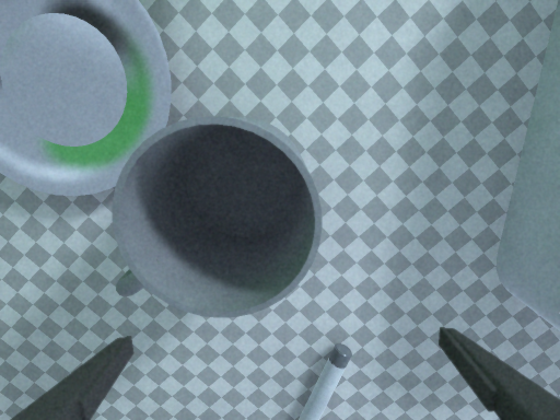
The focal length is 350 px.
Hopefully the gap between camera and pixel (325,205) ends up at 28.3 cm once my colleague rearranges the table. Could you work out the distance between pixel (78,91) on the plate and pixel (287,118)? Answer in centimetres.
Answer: Roughly 14.1 cm
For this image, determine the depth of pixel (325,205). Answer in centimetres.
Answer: Roughly 25.5 cm
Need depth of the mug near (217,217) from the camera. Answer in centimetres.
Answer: Roughly 25.4 cm
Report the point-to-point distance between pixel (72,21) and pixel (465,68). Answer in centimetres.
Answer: Roughly 25.7 cm
